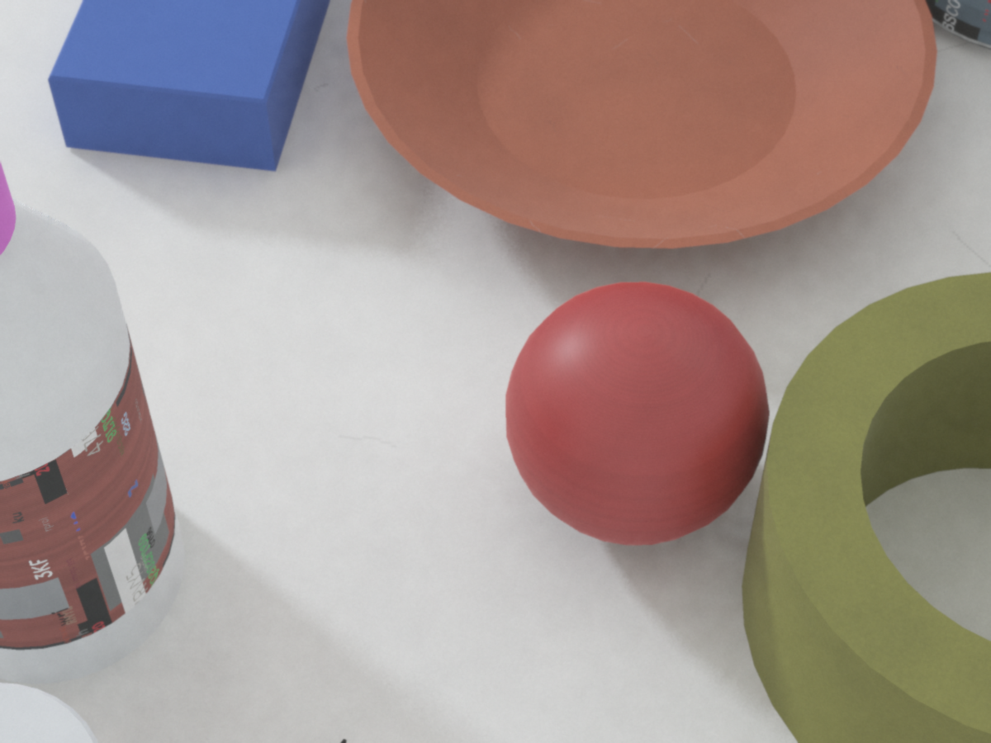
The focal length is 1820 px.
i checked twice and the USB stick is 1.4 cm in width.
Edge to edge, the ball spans 5.5 cm.
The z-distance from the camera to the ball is 36.4 cm.
